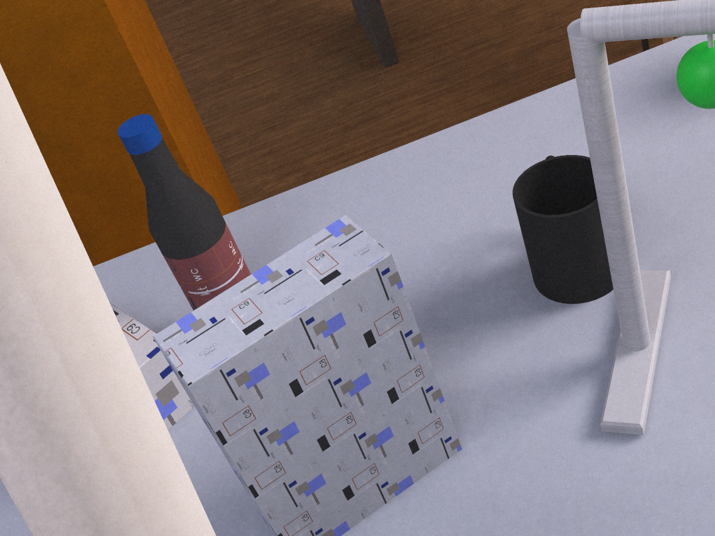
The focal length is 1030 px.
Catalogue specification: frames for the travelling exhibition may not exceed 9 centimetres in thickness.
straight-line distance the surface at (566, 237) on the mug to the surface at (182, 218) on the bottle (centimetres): 30.6
